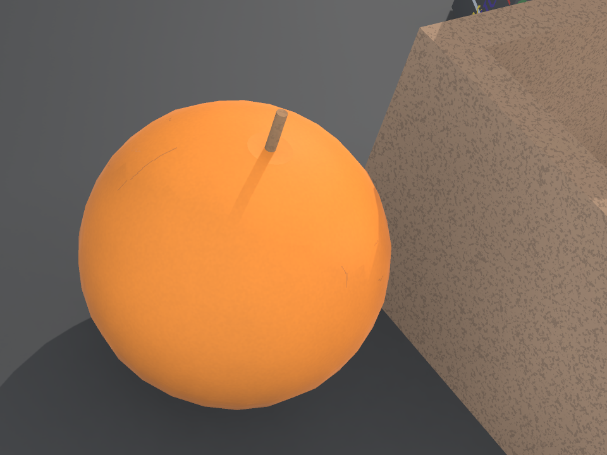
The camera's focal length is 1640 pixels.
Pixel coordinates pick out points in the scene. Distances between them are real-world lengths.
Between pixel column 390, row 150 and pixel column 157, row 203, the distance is 7.9 cm.
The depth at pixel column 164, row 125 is 36 cm.
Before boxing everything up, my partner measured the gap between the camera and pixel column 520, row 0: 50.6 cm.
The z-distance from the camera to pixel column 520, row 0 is 50.6 cm.
